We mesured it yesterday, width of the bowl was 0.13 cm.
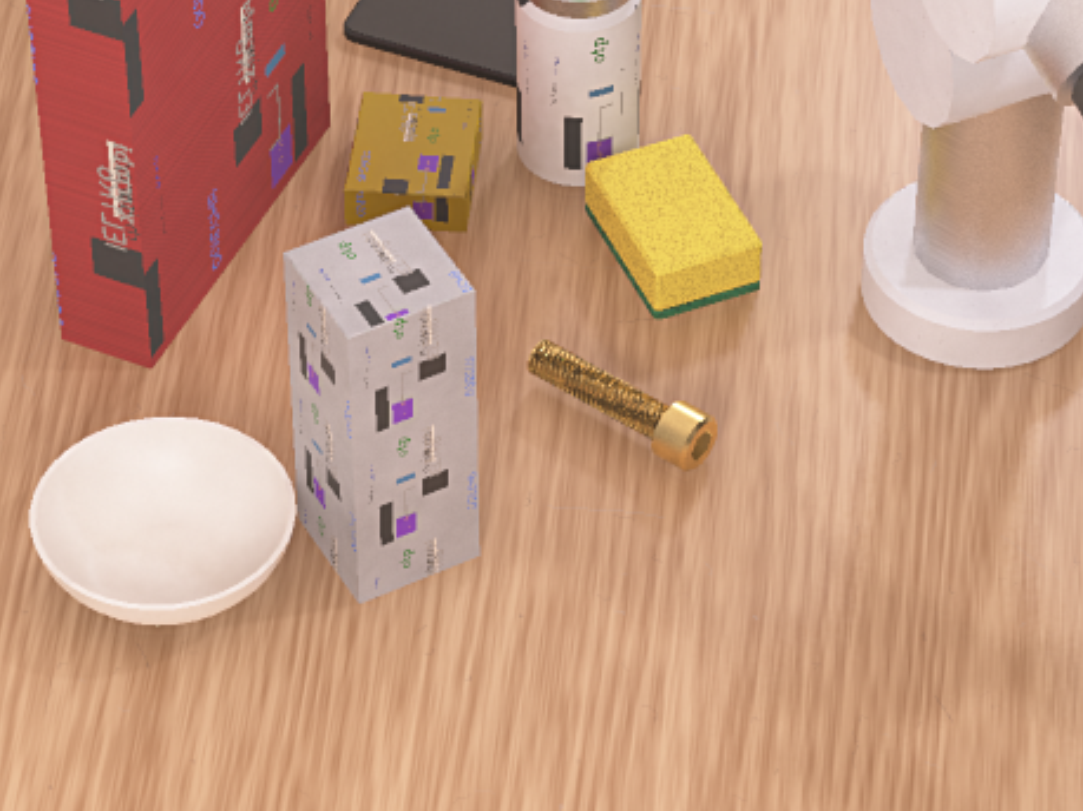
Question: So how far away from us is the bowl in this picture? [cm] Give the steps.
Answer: 0.13 cm can't be right, so I'll go by the picture.
True size ≈ 12.9 cm
Edge pixels: (31, 521), (293, 521)
Size in pixels = 293 - 31 = 262 px
Focal length ≈ 4720 px
Distance = focal length × true size / size in pixels = 4720 × 12.9 / 262 = 232.4 cm
